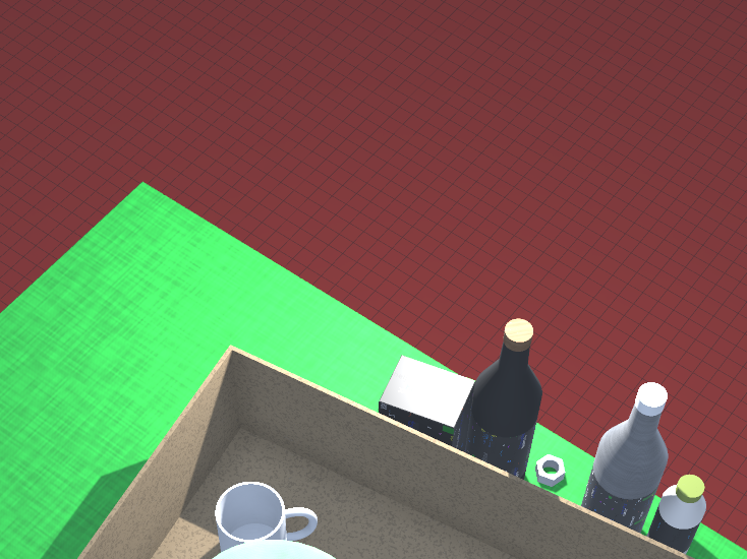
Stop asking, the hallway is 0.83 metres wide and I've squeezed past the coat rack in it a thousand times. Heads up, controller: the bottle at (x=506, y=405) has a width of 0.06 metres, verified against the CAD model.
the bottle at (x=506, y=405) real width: 0.06 metres
